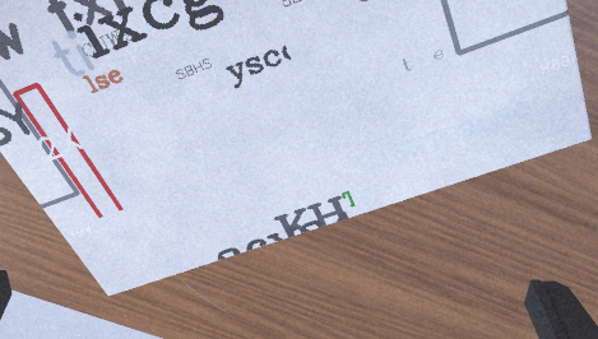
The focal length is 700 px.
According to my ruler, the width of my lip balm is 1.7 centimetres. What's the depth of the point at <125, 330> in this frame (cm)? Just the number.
133
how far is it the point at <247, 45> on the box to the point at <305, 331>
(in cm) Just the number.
20.2
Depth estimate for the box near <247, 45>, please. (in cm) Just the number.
21.1
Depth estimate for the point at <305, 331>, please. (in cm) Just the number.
37
